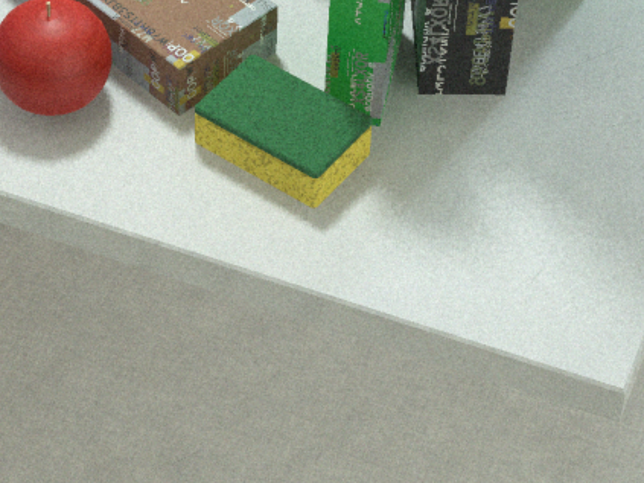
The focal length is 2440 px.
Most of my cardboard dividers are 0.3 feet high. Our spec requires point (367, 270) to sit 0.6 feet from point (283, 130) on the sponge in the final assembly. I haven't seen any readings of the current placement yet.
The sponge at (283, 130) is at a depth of 4.9 feet.
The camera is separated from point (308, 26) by 5.2 feet.
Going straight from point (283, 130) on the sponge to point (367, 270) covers 0.3 feet.
